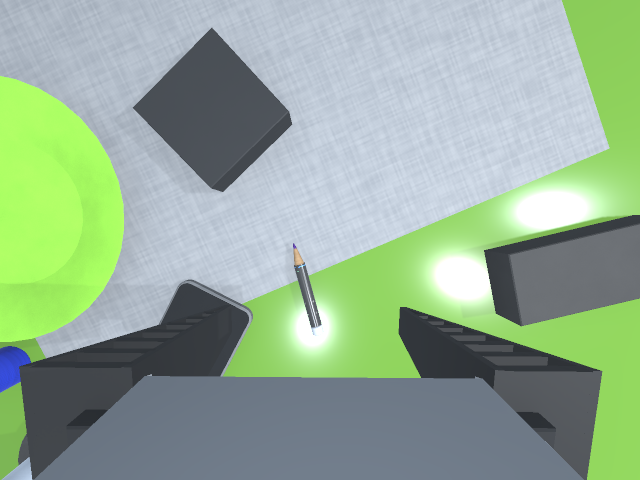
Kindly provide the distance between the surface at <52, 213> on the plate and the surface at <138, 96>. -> The distance is about 0.136 meters.
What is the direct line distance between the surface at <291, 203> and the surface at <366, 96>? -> It's about 0.122 meters.
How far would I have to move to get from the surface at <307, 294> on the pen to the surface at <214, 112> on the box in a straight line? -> 0.175 meters
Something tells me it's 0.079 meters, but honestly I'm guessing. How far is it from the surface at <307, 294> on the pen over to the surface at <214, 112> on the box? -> About 0.175 meters apart.
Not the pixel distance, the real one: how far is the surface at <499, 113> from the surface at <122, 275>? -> The distance is about 0.394 meters.
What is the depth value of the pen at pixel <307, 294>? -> I'd estimate 0.229 meters.
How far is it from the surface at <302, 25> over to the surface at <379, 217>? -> That's roughly 0.19 meters.
